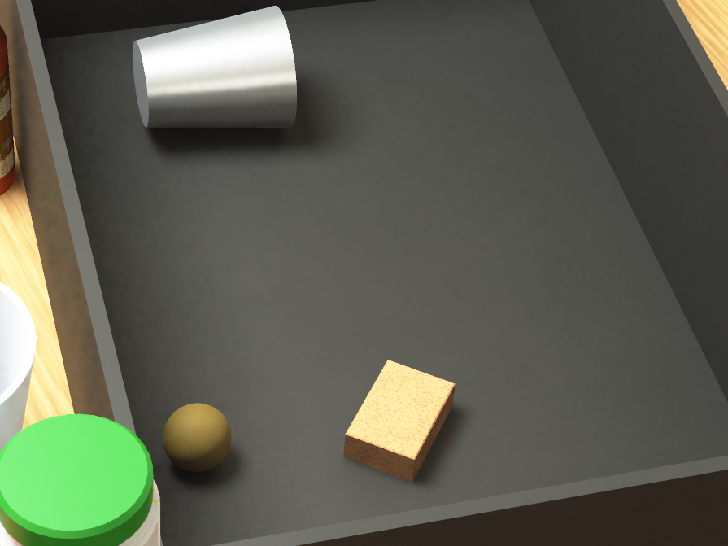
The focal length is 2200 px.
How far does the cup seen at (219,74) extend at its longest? 0.11m
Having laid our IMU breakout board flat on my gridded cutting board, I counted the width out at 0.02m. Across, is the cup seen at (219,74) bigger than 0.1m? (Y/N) N
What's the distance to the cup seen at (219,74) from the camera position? 1.44m
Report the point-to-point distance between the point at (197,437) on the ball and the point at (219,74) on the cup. 0.29m
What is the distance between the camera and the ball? 1.26m
